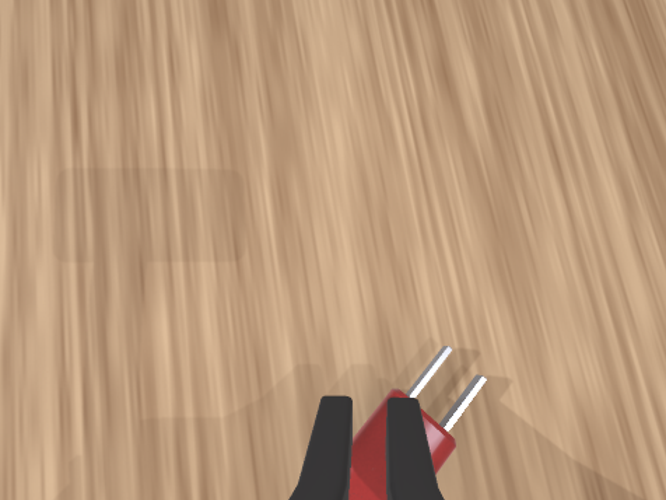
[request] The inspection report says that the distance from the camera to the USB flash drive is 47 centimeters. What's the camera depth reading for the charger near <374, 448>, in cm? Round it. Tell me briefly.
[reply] Approximately 13 centimeters.
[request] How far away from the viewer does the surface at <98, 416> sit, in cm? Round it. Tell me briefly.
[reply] It's 15 centimeters away.
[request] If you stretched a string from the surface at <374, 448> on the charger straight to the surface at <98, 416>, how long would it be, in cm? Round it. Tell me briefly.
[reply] My estimate is 8 centimeters.
